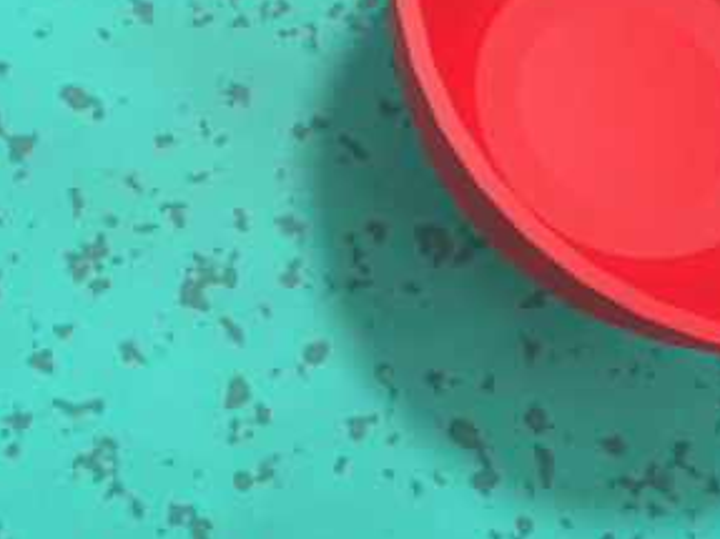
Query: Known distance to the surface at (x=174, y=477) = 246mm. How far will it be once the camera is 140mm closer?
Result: That comes to 106mm.
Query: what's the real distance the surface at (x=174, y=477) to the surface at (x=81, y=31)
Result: Straight line: 107mm.
